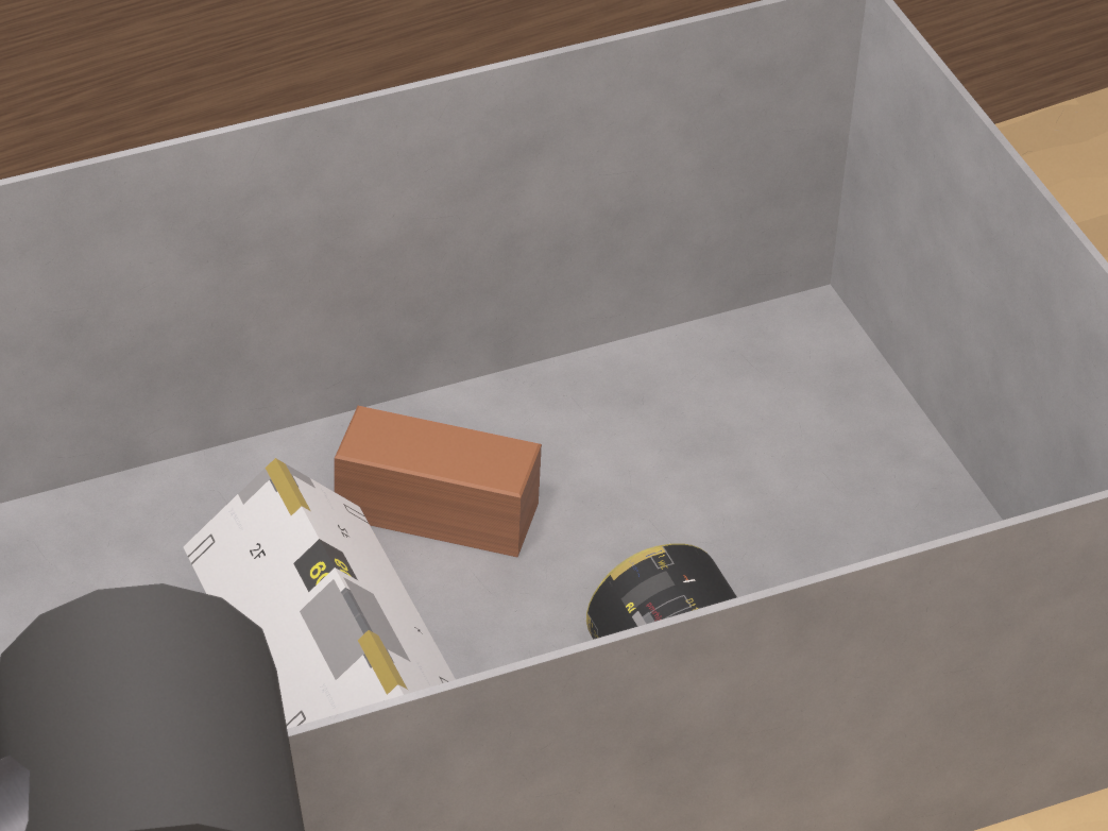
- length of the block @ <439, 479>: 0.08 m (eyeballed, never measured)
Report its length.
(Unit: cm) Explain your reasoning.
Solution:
Distance ~ 191.0 cm
Opposite edges: (335, 459), (538, 502)
Apparent span = sqrt((538 - 335)**2 + (502 - 459)**2) = 208 px
Focal length ~ 3590 px
Physical span = distance * apparent span / focal length = 191.0 * 208 / 3590 = 11.1 cm
